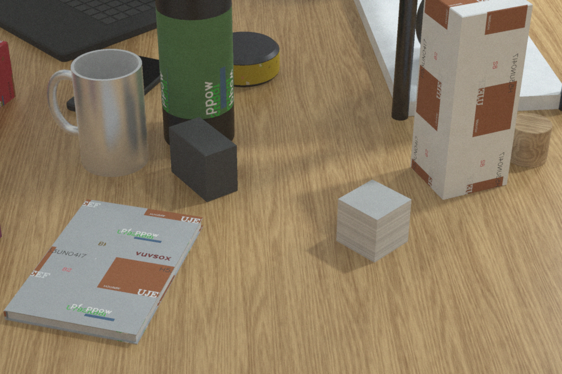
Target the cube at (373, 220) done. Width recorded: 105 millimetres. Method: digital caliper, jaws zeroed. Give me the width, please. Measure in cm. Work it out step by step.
True span ≈ 10.5 cm (your figure)
No estimate is needed, so the answer is 10.5 cm.
